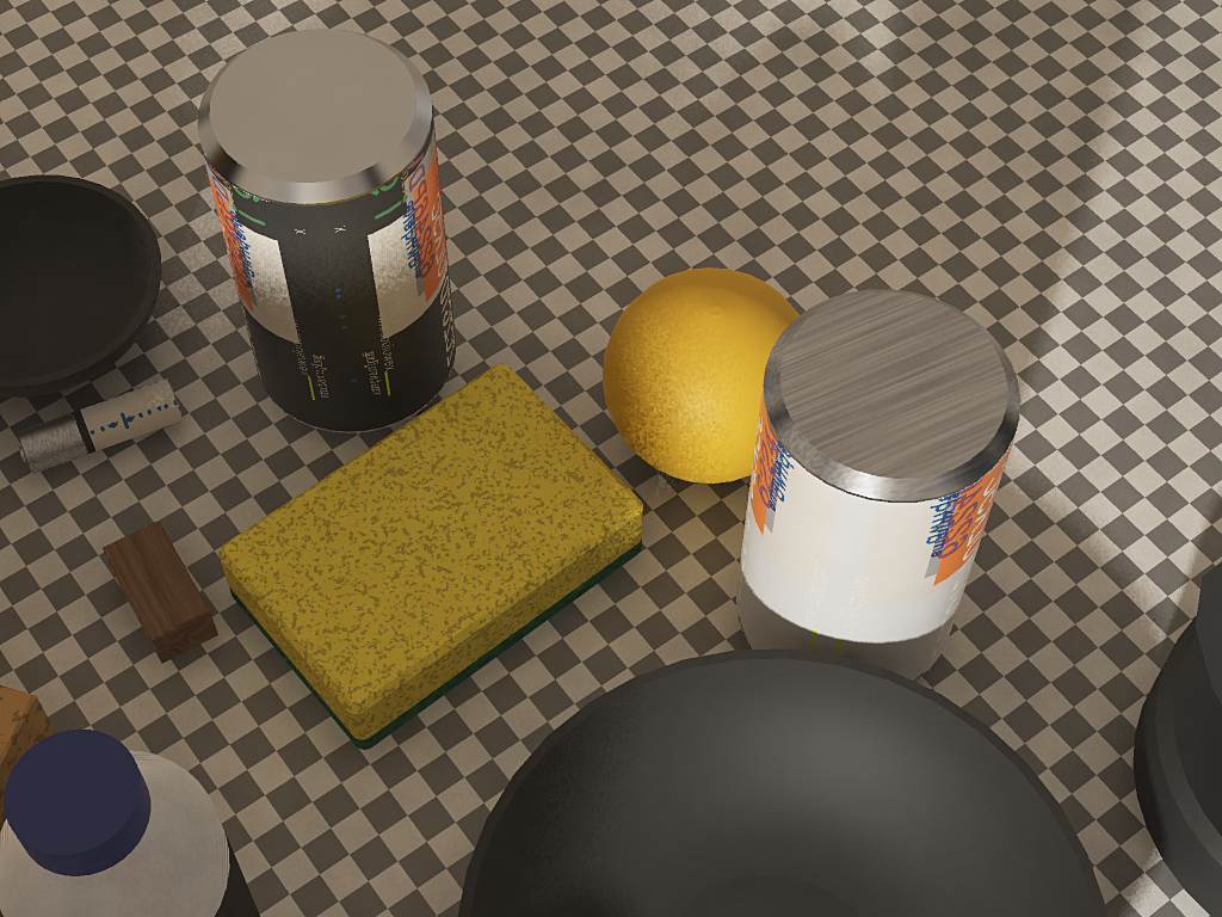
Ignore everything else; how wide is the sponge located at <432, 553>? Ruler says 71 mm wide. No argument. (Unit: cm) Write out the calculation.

Real size = 7.1 cm (your figure)
So the width is 7.1 cm.
